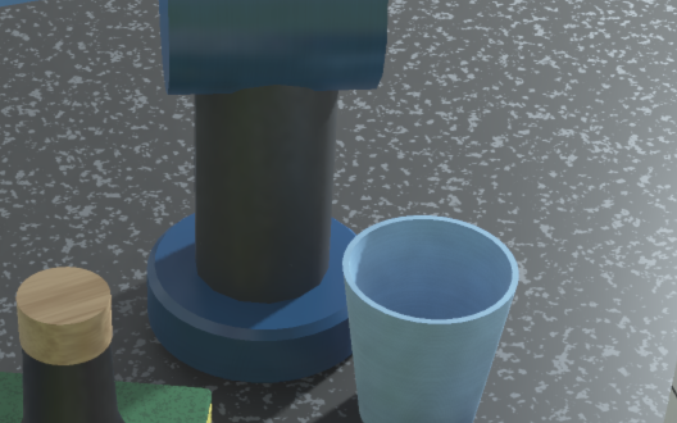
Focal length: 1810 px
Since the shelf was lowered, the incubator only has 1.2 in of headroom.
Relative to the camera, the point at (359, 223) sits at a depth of 40.2 in.
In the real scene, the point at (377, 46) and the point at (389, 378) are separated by 6.1 in, point to point.
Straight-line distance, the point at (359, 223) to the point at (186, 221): 4.4 in.
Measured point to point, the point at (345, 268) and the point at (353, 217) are 7.3 in apart.
